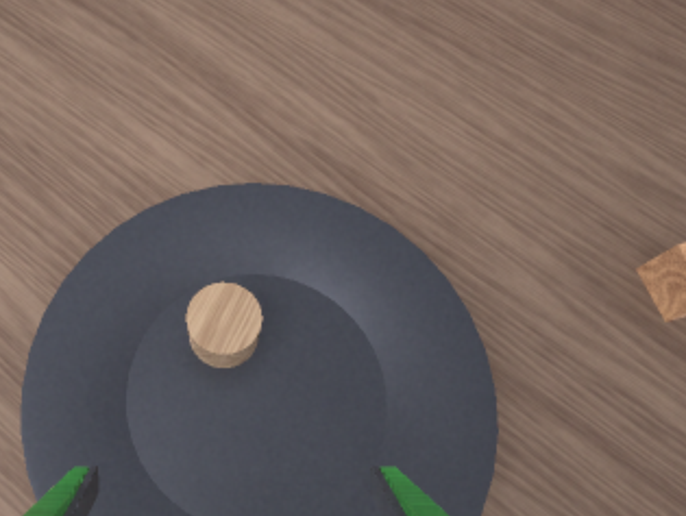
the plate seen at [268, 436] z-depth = 26 centimeters
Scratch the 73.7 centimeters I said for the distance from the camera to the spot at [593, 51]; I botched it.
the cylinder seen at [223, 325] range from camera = 25 centimeters
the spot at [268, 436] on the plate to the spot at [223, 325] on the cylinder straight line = 5.6 centimeters
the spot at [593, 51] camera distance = 39.4 centimeters
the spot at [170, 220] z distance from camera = 28.4 centimeters
